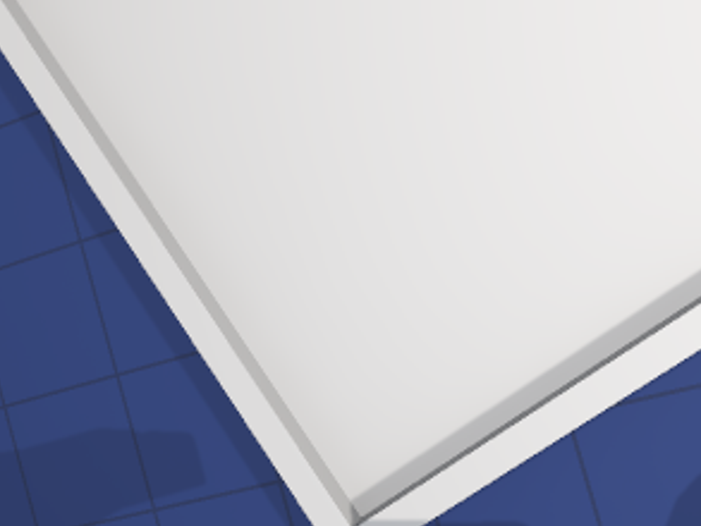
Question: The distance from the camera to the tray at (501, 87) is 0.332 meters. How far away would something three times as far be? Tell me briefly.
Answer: It works out to 0.996 meters.

